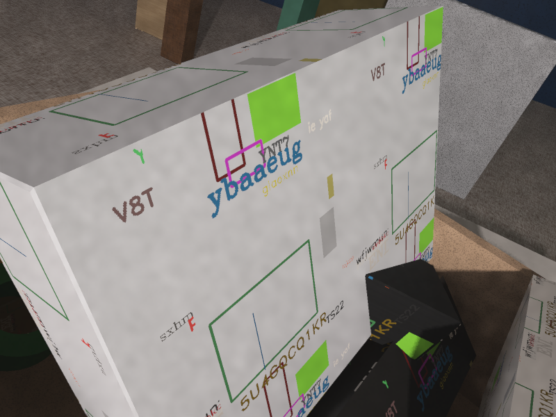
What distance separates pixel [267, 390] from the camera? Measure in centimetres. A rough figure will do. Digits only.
17

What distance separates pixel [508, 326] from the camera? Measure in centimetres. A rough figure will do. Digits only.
30

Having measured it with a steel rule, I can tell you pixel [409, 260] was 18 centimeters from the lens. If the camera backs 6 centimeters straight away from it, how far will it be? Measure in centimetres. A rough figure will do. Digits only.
24

